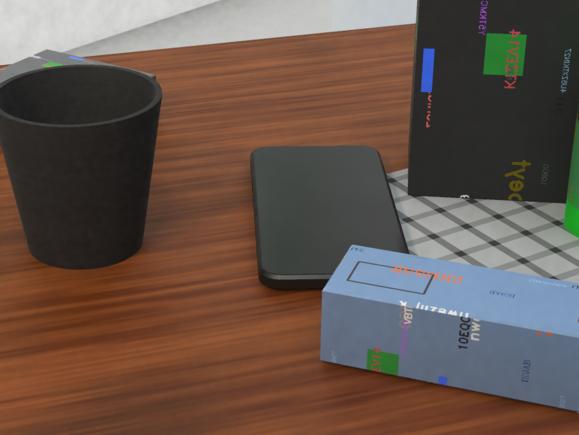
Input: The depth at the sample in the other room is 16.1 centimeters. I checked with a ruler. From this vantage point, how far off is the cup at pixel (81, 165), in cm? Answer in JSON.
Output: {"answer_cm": 58.6}
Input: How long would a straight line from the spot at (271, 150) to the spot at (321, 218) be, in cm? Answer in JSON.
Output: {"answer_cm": 8.9}
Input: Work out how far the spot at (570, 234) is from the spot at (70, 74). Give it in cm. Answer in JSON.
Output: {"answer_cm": 26.8}
